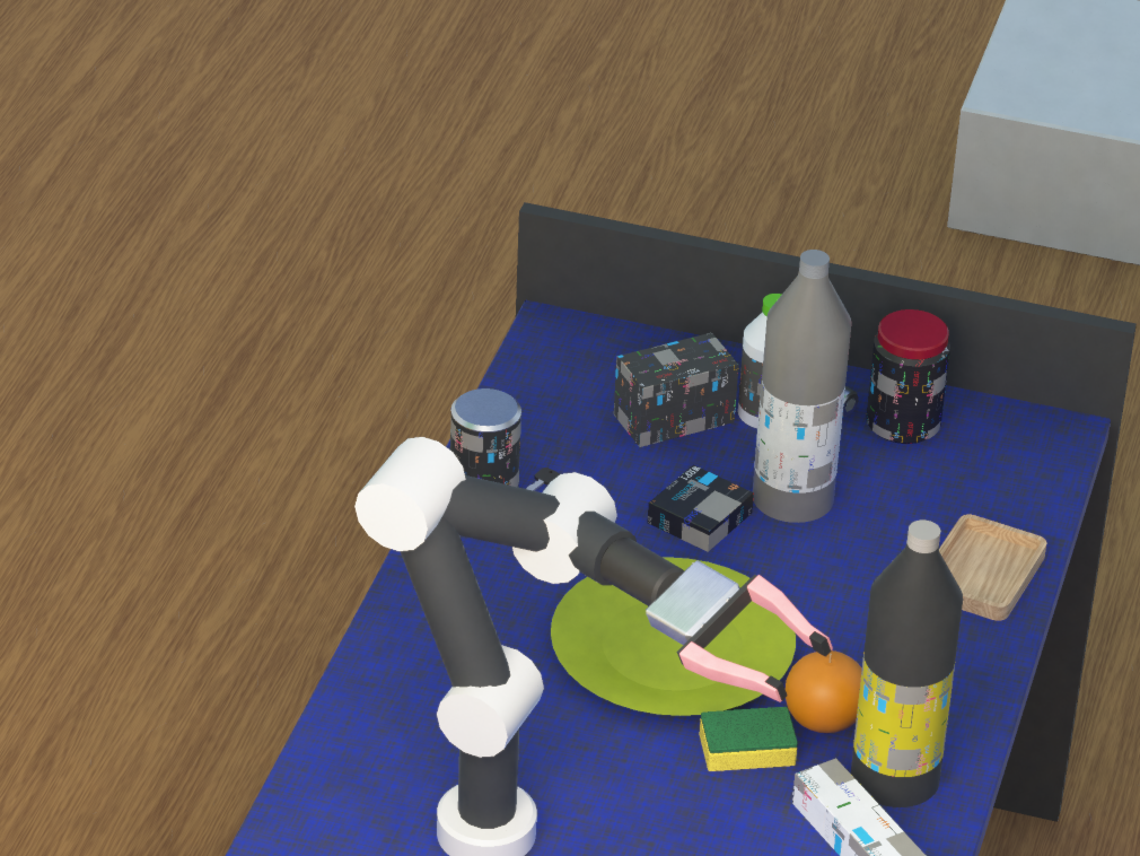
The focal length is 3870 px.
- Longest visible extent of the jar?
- Roughly 0.15 m at its longest.
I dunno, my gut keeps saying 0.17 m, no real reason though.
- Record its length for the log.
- Estimated 0.15 m.
